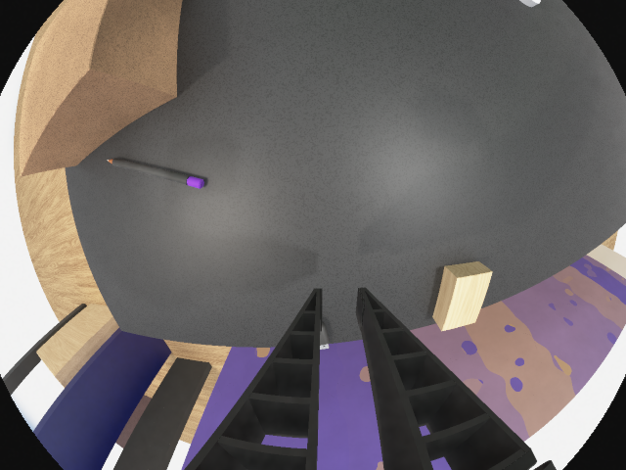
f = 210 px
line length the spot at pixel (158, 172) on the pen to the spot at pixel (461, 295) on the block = 27 cm
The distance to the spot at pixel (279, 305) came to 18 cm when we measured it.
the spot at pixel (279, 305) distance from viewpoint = 18 cm
